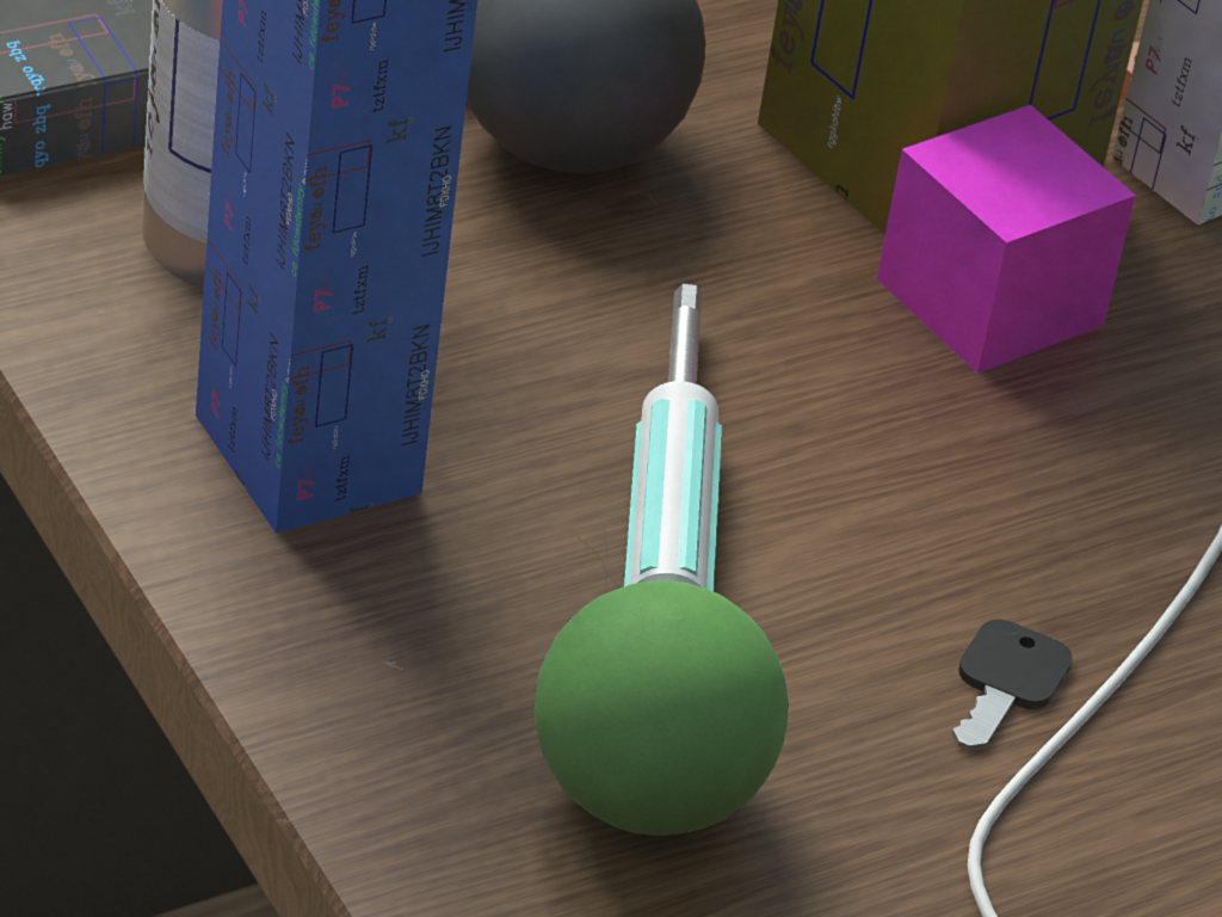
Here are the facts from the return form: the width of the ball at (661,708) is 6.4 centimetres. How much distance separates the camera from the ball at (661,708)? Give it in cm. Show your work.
True span = 6.4 cm, as given
Endpoints: (549, 652), (775, 764)
Apparent span = sqrt((775 - 549)^2 + (764 - 652)^2) = 252 px
Focal length: about 4240 px
Depth = focal length * true span / apparent span = 4240 * 6.4 / 252 = 107.7 cm
